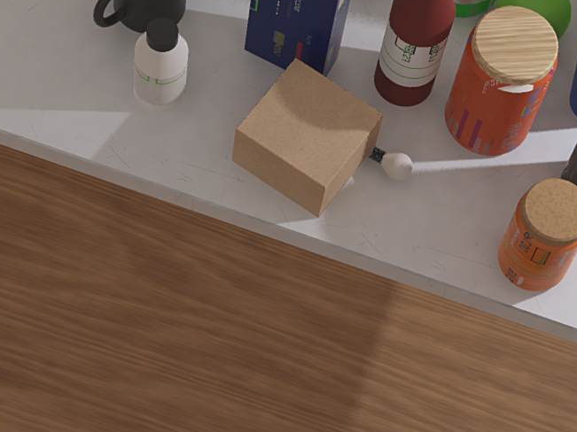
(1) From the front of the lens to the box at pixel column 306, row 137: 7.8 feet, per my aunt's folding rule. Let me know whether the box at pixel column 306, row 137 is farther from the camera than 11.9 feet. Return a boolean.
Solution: False
